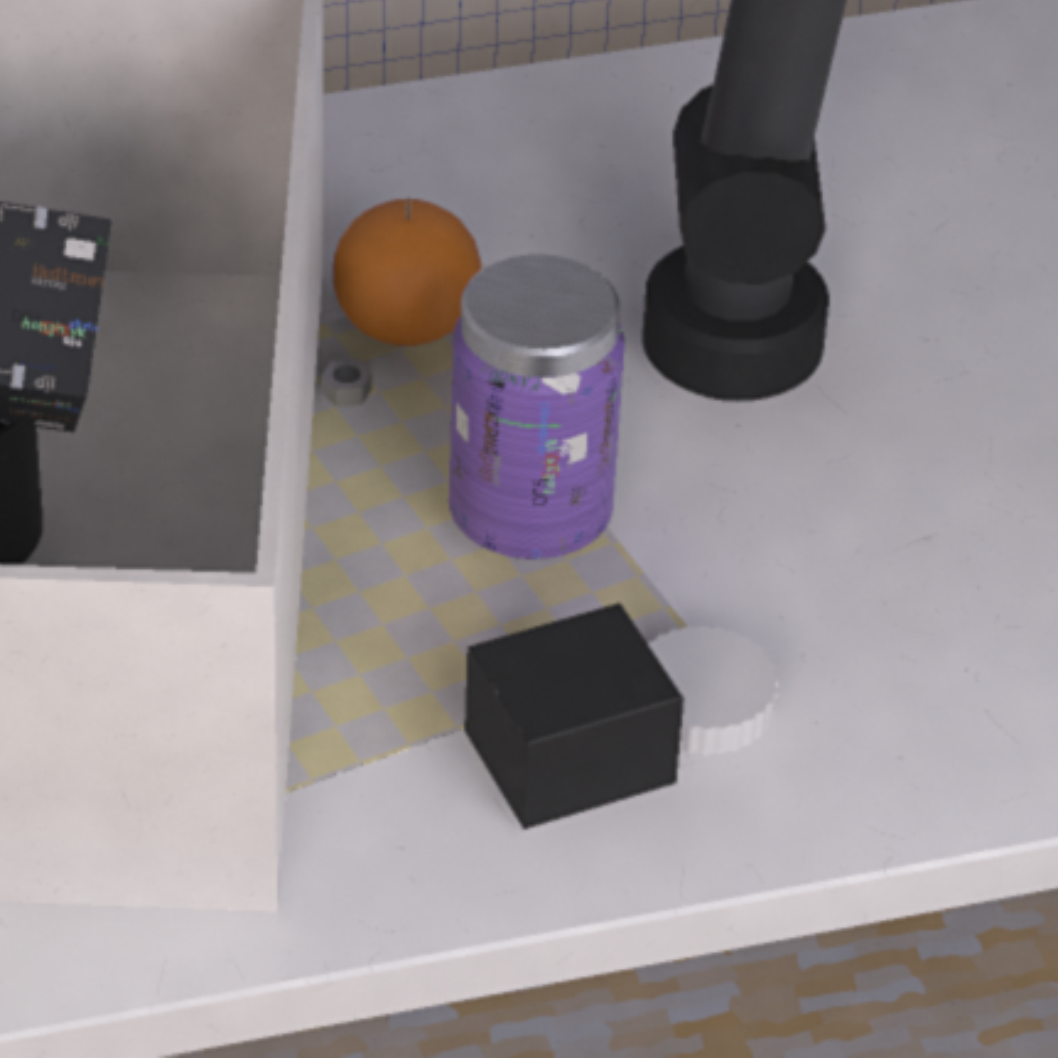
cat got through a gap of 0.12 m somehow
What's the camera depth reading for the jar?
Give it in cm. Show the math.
Real span ≈ 12.6 cm
Endpoints: (525, 558), (544, 257)
Apparent span = √((544 − 525)² + (558 − 257)²) = 302 px
Focal length ≈ 3880 px
Depth = focal length × real span / apparent span = 3880 × 12.6 / 302 = 161.9 cm
